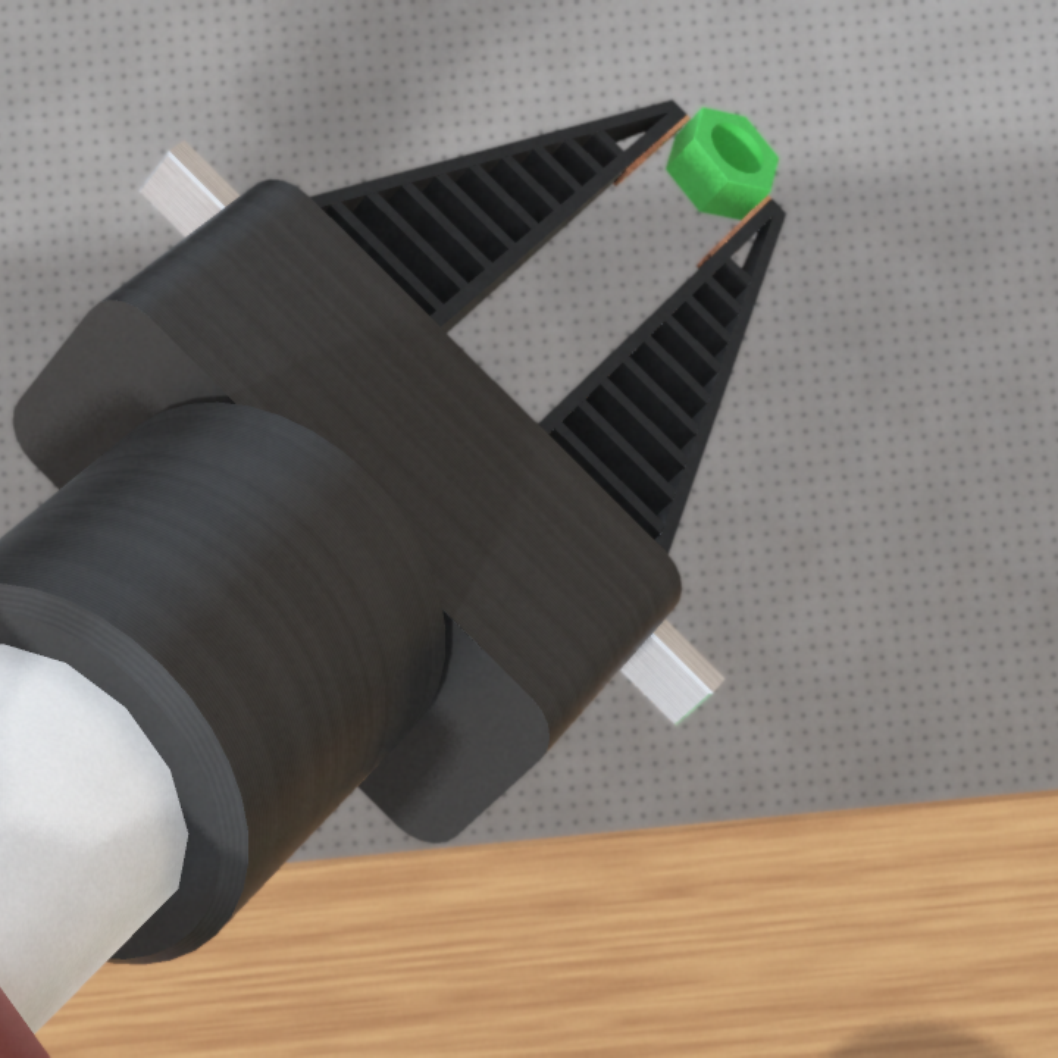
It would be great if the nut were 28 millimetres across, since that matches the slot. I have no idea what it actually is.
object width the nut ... 21 millimetres
